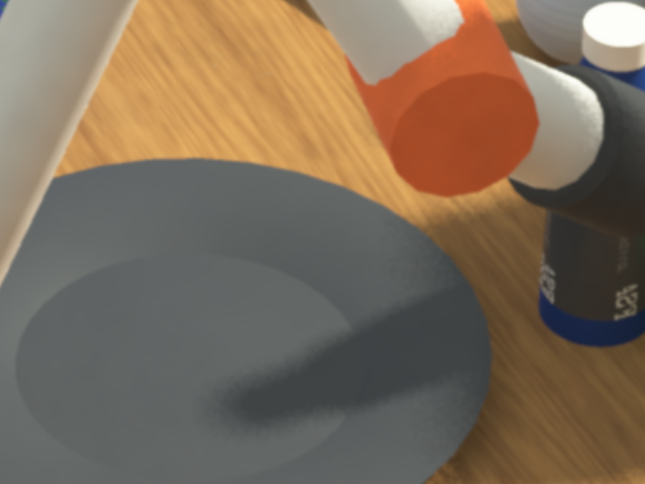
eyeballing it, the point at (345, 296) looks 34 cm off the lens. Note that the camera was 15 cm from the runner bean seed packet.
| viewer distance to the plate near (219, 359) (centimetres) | 200 |
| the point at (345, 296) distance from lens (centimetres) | 203 |
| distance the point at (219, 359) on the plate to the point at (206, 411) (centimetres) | 3 |
